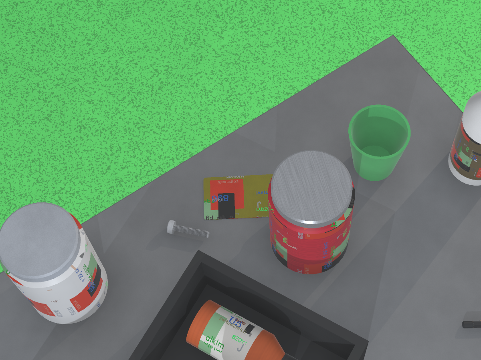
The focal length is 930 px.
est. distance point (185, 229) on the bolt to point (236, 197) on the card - 73 mm
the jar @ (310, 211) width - 84 mm
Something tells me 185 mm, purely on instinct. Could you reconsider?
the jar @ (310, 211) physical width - 84 mm
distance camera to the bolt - 1062 mm
